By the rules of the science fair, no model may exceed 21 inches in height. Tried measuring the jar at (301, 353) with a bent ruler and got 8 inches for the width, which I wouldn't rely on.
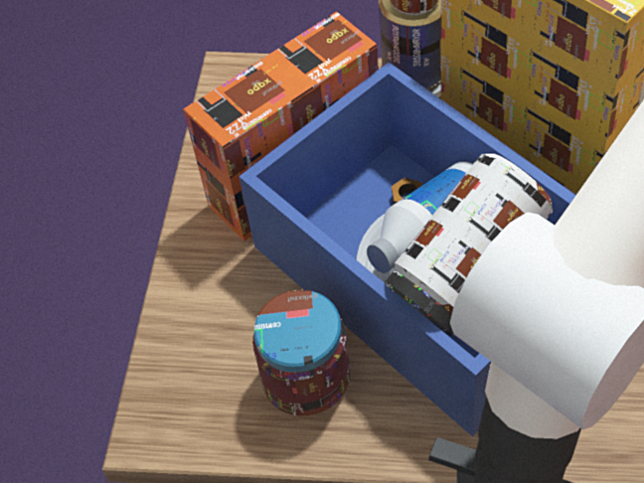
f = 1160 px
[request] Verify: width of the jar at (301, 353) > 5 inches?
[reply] Nope
